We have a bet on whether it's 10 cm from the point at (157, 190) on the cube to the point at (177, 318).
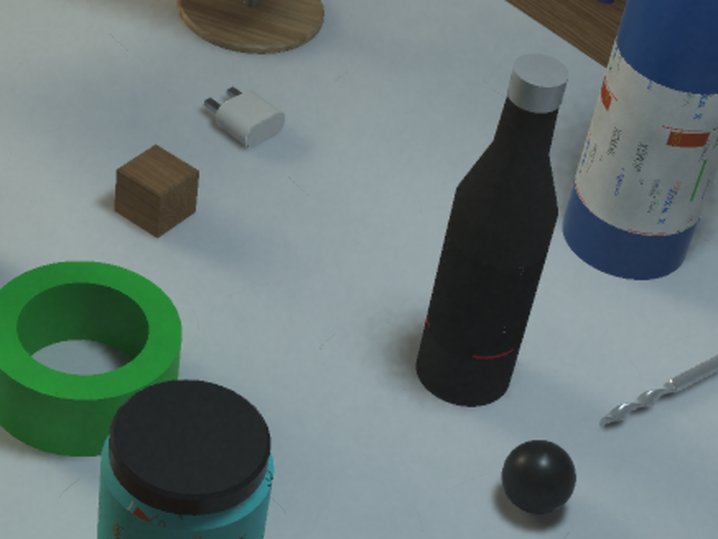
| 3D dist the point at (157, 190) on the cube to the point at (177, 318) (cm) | 12.8 |
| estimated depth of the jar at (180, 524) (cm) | 80.2 |
